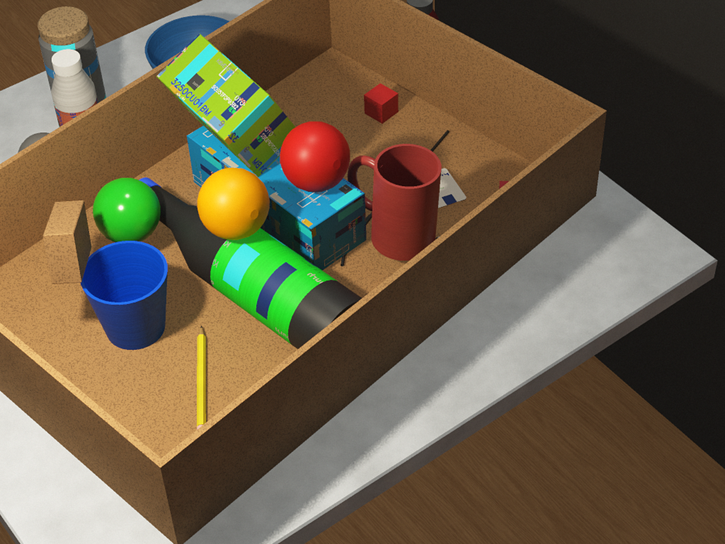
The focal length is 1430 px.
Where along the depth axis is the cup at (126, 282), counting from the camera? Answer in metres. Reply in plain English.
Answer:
Close to 1.43 metres.
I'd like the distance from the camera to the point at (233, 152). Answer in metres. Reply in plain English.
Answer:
The point at (233, 152) sits about 1.47 metres away.
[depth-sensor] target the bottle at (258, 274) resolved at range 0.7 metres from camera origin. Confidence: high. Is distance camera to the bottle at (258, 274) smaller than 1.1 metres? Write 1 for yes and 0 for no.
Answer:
1
